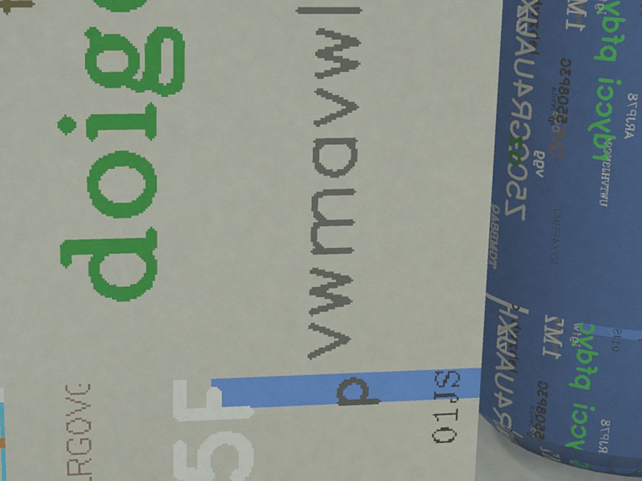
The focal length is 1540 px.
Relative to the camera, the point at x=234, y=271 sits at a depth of 0.184 meters.
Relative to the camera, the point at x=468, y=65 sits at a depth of 0.182 meters.
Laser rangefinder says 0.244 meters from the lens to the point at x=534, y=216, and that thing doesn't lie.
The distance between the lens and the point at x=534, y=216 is 0.244 meters.
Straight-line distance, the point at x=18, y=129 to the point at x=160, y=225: 0.02 meters.
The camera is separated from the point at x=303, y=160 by 0.182 meters.
